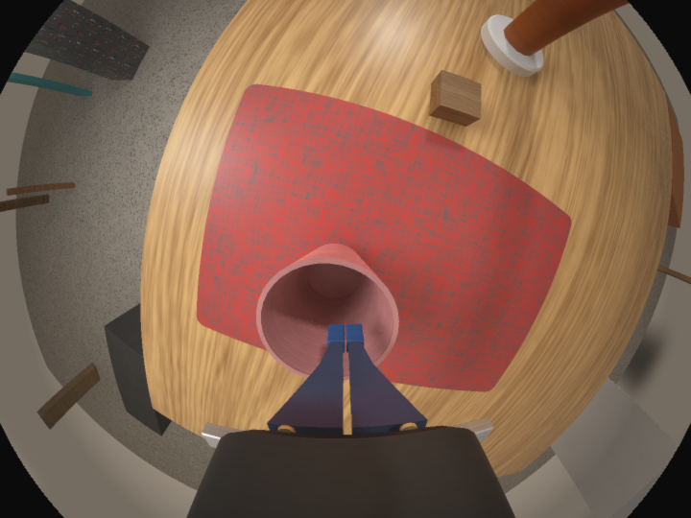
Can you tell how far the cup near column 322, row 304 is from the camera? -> 219 millimeters
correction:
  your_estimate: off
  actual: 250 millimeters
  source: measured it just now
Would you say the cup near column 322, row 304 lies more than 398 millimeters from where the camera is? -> no
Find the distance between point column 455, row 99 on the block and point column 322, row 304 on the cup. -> 259 millimeters
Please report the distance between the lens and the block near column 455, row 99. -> 186 millimeters
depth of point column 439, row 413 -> 331 millimeters
